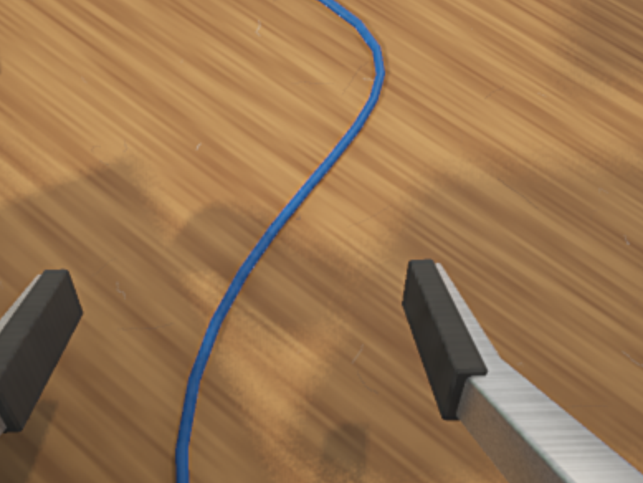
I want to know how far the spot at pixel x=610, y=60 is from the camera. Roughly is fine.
19 centimetres.
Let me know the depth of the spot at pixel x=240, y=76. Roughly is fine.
16 centimetres.
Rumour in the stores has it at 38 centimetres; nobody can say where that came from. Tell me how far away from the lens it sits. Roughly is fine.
16 centimetres.
